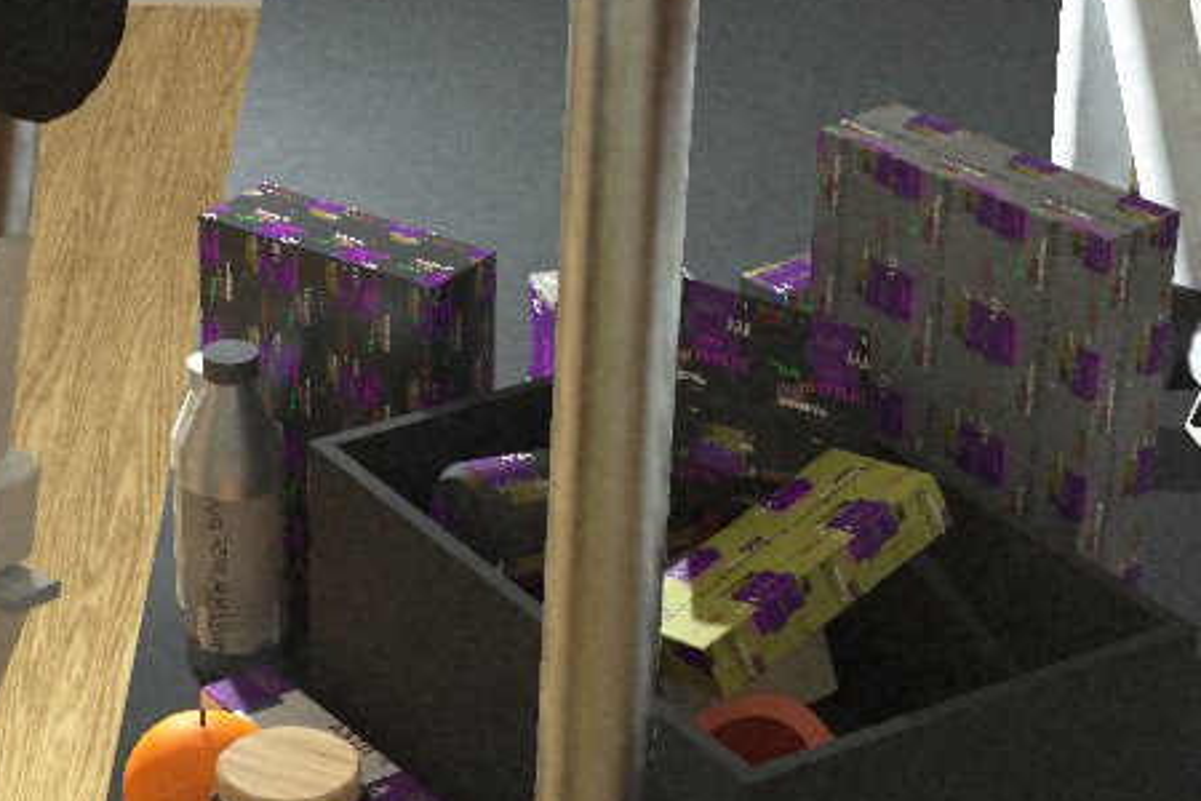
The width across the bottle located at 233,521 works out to 0.05 metres.
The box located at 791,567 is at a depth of 1.74 metres.
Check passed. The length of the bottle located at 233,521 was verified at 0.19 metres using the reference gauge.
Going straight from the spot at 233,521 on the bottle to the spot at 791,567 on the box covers 0.34 metres.
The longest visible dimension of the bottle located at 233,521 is 0.19 metres.
